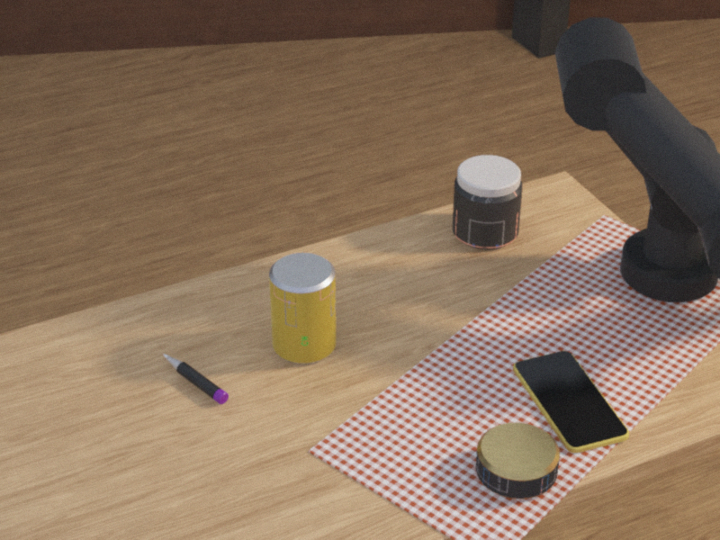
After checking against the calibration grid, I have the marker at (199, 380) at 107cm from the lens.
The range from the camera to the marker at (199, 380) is 107cm.
